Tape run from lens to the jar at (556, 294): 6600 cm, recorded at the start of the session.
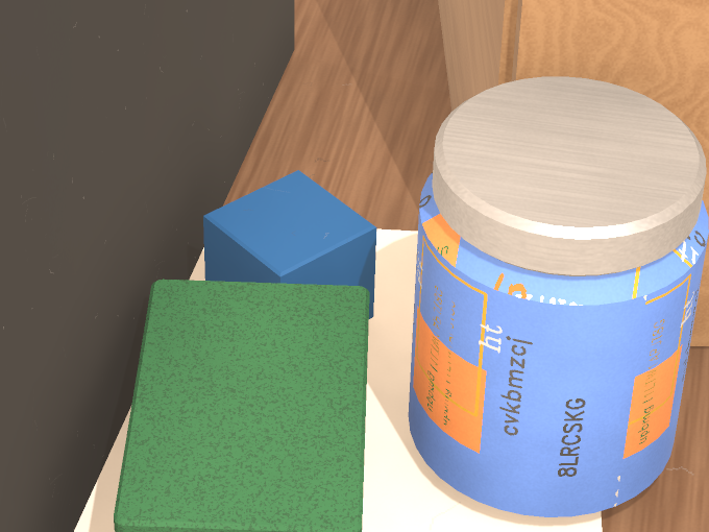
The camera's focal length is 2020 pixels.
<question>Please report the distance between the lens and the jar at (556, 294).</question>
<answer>That 6600 cm doesn't fit this picture. I'd estimate 48.7 cm.</answer>
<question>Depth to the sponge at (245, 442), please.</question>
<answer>50.8 cm.</answer>
